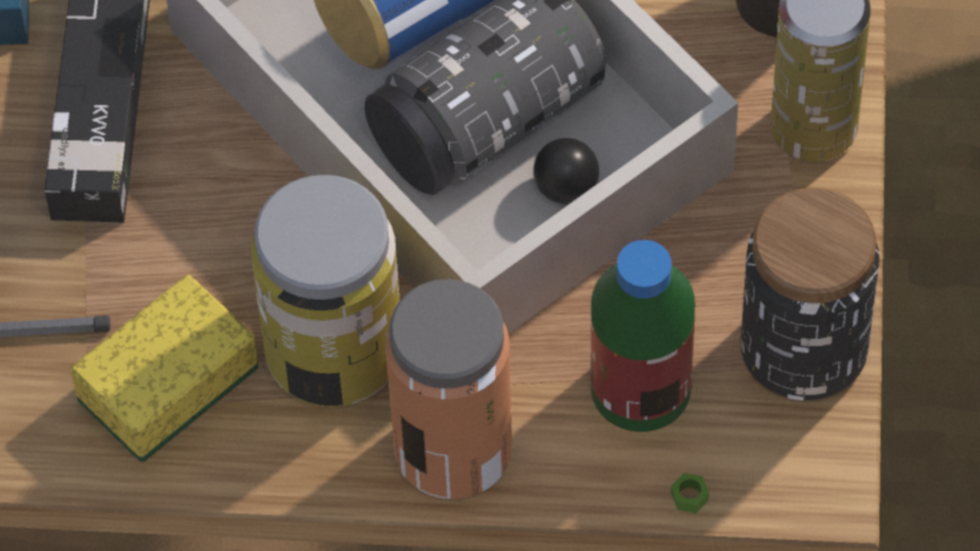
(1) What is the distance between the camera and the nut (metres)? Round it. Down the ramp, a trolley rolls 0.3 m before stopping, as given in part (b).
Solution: 2.3 m
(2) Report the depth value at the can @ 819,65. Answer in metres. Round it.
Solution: 2.3 m
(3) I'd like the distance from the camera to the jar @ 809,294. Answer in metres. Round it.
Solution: 2.2 m
